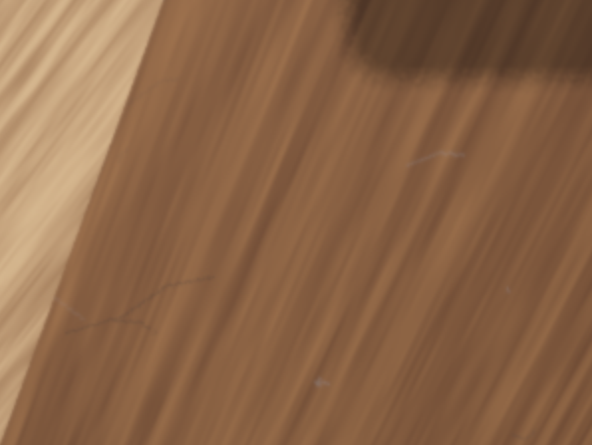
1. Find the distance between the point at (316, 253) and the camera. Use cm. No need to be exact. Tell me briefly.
About 12 centimetres.
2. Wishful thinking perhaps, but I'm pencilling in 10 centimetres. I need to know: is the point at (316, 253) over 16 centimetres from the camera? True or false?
False.
